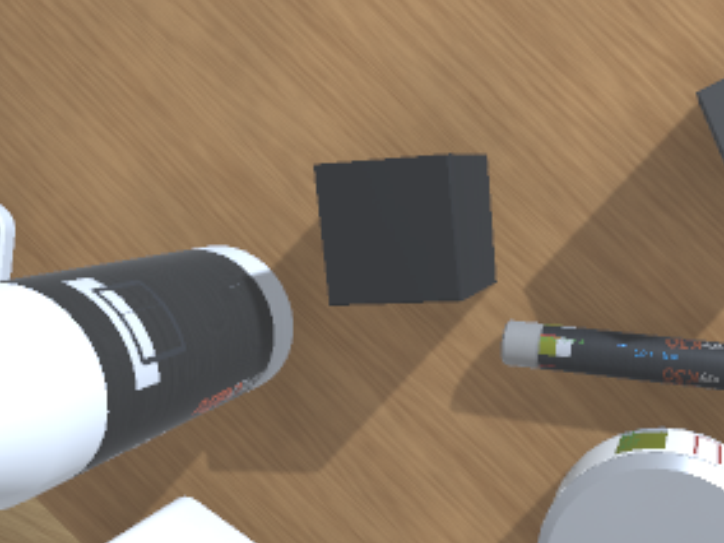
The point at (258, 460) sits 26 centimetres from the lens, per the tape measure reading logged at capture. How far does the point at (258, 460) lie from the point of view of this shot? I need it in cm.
26 centimetres
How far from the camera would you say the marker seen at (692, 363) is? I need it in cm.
approximately 19.4 centimetres
